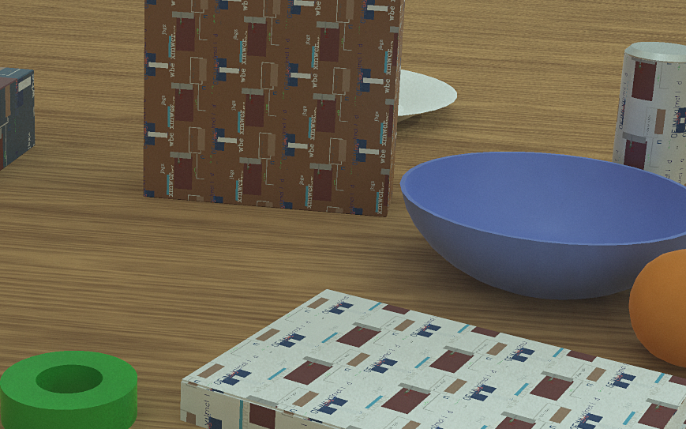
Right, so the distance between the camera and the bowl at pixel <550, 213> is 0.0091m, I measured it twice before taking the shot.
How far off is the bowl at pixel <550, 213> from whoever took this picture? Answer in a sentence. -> It looks closer to 0.928m, so I'd double-check that 0.0091m.
